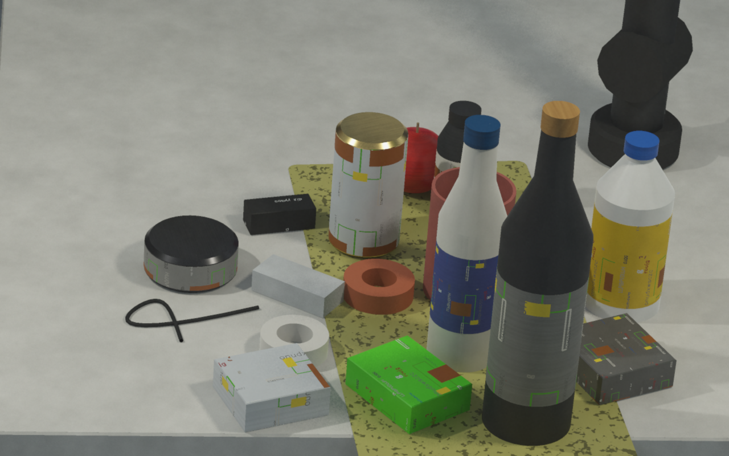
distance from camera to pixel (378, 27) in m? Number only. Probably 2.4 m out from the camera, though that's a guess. 3.11
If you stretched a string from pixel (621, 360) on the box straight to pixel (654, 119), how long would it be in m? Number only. 0.4
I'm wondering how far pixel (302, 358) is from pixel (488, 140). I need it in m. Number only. 0.25
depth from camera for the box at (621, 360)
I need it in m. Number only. 2.54
